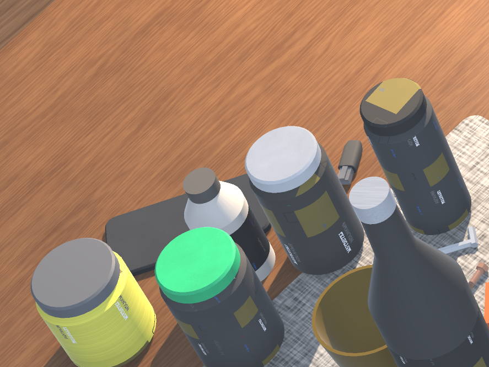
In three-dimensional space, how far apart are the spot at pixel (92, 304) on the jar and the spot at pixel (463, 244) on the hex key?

0.32 m

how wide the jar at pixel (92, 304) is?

0.08 m

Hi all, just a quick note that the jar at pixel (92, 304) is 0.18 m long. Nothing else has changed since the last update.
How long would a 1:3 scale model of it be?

0.06 m

